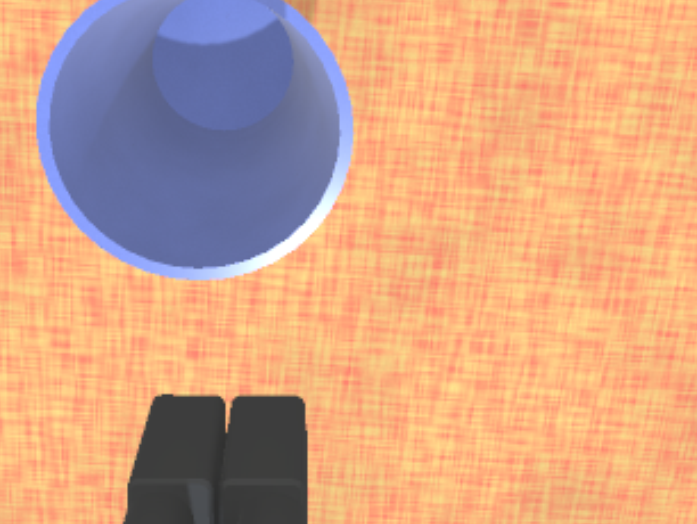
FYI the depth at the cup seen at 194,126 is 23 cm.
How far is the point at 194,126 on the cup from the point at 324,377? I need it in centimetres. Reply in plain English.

A straight line from the point at 194,126 on the cup to the point at 324,377 would be 7.5 cm long.

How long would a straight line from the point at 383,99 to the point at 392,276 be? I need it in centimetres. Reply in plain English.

The point at 383,99 and the point at 392,276 are 4.6 cm apart.

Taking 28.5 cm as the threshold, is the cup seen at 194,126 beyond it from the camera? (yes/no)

no

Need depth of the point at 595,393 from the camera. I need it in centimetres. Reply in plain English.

The range from the camera to the point at 595,393 is 26.7 cm.

